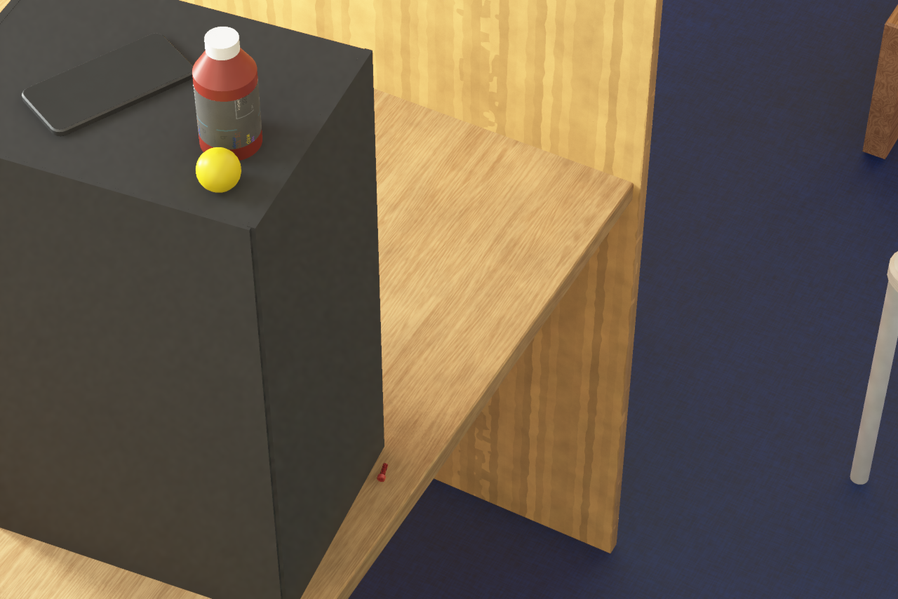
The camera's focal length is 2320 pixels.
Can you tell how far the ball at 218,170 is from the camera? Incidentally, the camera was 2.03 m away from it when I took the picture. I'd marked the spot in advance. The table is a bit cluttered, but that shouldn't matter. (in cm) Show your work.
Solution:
Depth ≈ 203.0 cm, as given
No estimate is needed, so the answer is 203.0 cm.
